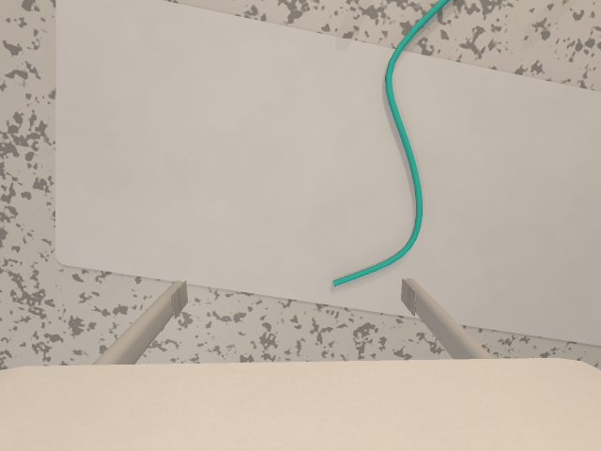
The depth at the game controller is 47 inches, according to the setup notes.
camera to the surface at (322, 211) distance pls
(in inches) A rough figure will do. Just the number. 11
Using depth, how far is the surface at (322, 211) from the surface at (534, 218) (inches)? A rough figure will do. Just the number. 8
